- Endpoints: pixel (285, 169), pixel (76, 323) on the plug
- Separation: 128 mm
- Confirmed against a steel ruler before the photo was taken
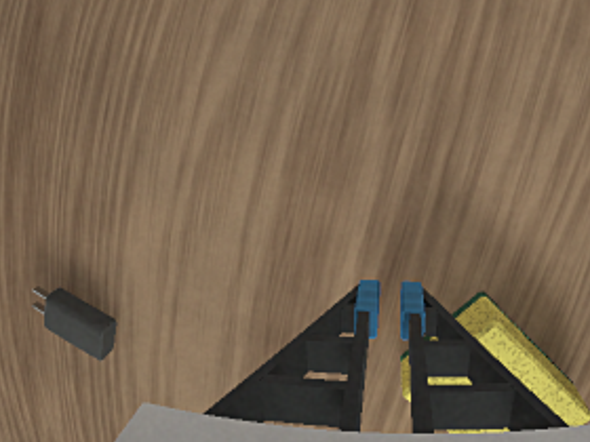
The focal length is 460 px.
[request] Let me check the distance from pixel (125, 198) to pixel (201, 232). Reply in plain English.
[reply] Straight line: 39 mm.
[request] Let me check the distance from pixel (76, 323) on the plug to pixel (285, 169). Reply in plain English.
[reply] It comes to 128 mm.
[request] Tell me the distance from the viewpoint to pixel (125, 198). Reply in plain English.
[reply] The depth is 199 mm.
